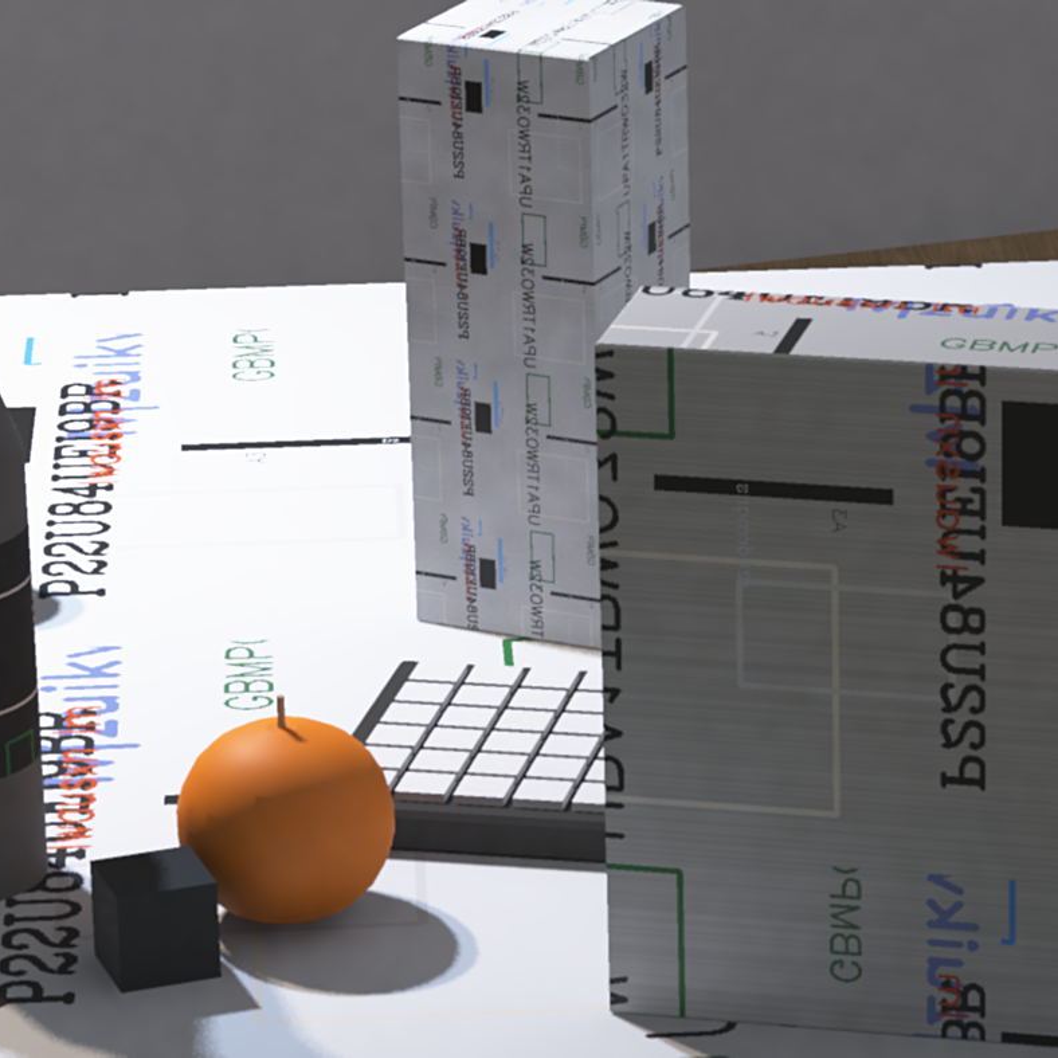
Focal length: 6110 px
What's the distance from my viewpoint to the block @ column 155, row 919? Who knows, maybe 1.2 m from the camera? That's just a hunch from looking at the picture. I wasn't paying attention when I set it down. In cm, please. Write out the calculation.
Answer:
Actual span ≈ 3.9 cm
Edge pixels: (93, 928), (218, 909)
Span in pixels = √((218 - 93)² + (928 - 909)²) = 126 px
Distance from the camera = focal length · actual span / span in pixels = 6110 · 3.9 / 126 = 189.1 cm
